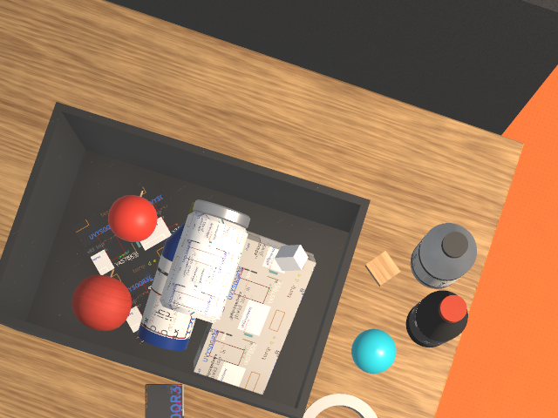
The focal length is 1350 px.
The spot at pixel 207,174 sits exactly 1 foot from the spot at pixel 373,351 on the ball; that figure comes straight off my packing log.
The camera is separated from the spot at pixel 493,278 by 9 feet.
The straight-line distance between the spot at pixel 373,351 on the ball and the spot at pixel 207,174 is 1 foot.
